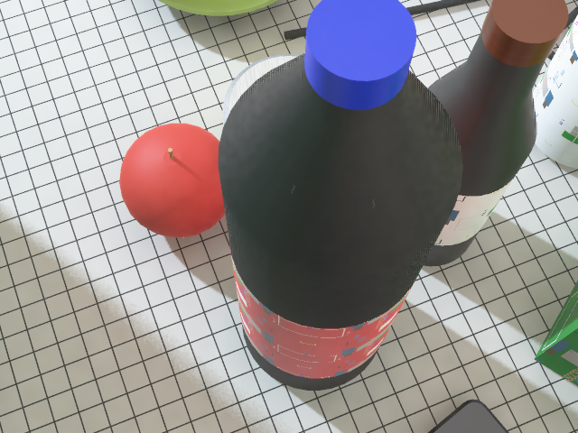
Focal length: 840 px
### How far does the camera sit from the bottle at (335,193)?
26.1 cm

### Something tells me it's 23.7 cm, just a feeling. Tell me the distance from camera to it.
26.1 cm

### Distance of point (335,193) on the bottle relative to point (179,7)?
34.4 cm

